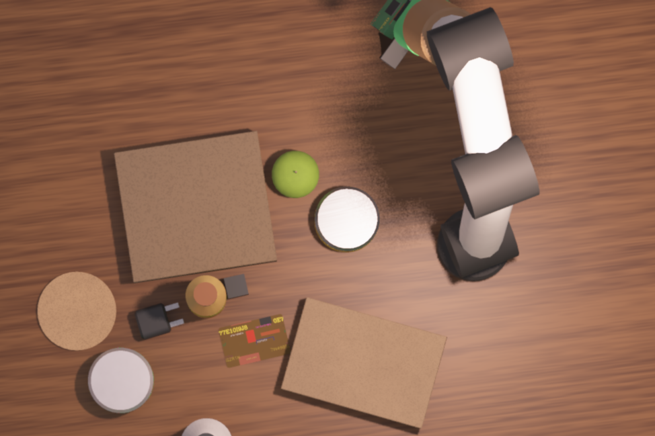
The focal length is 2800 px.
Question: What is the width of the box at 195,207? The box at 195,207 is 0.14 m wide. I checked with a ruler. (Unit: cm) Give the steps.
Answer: Real size ~ 14.0 cm (your figure)
Answer: 14.0 cm
